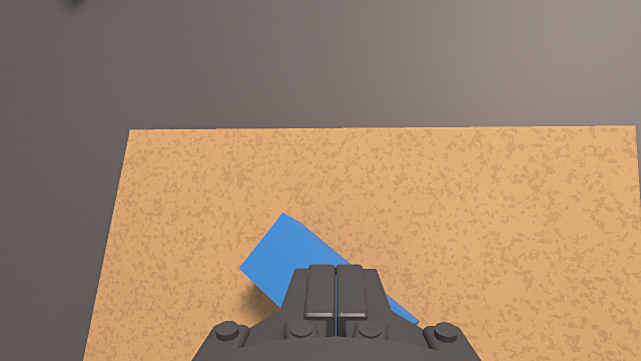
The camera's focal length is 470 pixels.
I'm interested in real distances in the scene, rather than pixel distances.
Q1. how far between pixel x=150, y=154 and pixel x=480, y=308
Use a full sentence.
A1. The distance from pixel x=150, y=154 to pixel x=480, y=308 is 0.167 m.

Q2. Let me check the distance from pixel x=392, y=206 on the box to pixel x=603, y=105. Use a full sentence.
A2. The vector from pixel x=392, y=206 on the box to pixel x=603, y=105 has a length of 0.105 m.

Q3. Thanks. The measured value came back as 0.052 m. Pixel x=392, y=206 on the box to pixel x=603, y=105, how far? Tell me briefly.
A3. Straight-line distance, pixel x=392, y=206 on the box to pixel x=603, y=105: 0.052 m.

